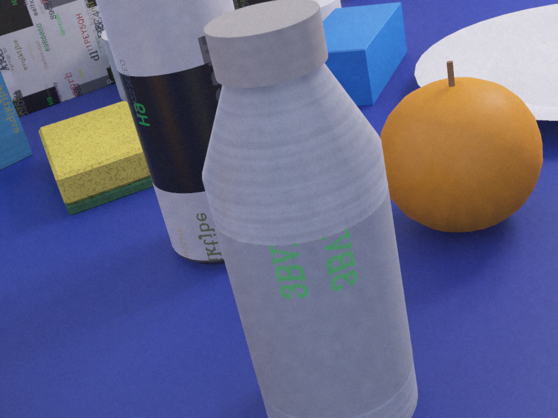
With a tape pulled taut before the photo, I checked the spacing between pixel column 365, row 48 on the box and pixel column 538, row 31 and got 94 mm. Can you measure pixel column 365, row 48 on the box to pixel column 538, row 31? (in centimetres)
It comes to 9.4 cm.

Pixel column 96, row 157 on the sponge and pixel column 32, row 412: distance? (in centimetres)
12.6 cm

